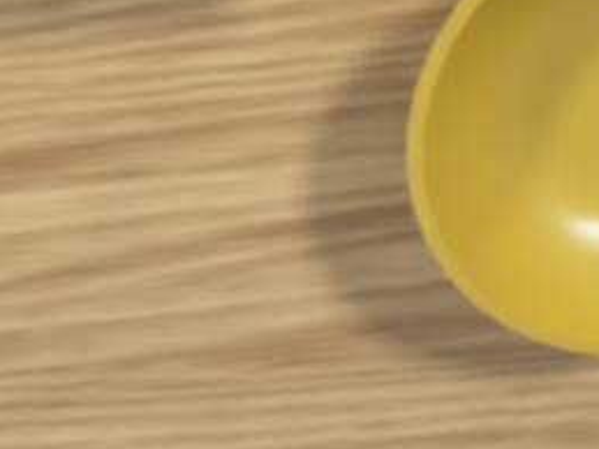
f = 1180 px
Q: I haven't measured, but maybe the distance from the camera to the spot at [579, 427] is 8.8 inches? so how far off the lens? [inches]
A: 11.4 inches
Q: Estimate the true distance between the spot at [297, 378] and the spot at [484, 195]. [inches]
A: 2.7 inches
